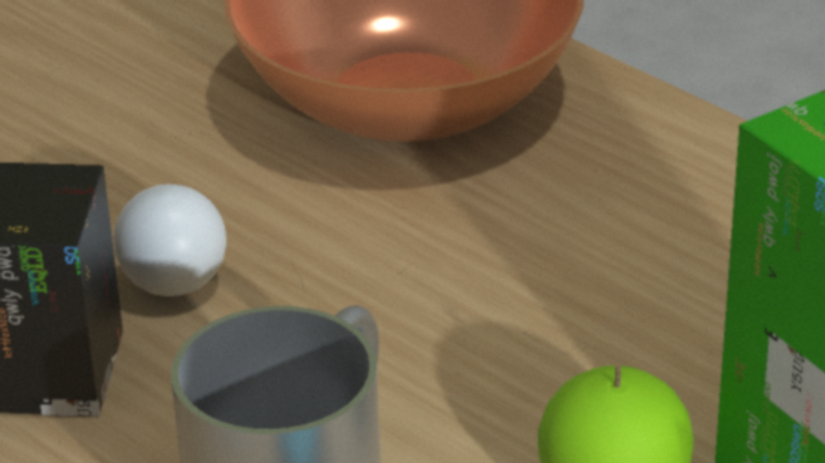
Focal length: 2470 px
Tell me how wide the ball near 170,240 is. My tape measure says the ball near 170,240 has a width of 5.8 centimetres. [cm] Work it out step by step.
Real size = 5.8 cm (from the question)
No estimate is needed, so the answer is 5.8 cm.
